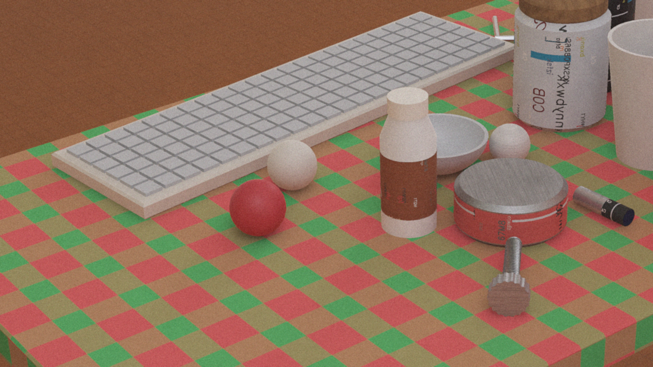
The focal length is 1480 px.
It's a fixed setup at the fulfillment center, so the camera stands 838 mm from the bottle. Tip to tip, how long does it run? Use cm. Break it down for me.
Depth: about 83.8 cm (from the question)
Edges: (408, 87), (408, 237)
Size in pixels = 237 - 87 = 150 px
Actual size = depth * size in pixels / focal length = 83.8 * 150 / 1480 = 8.5 cm
